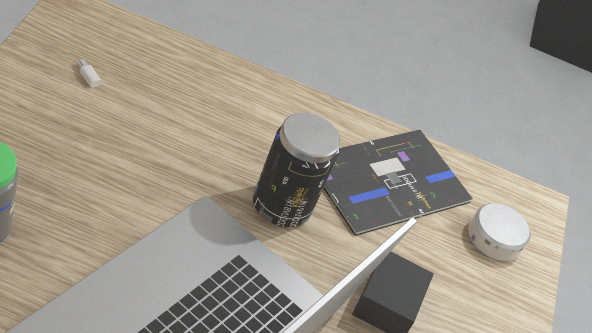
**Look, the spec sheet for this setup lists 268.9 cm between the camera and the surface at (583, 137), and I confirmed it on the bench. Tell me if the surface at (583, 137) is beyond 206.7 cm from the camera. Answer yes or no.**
Yes

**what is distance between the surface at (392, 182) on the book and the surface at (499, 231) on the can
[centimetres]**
16.8 cm

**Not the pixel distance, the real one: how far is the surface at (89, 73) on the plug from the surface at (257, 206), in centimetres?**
31.8 cm

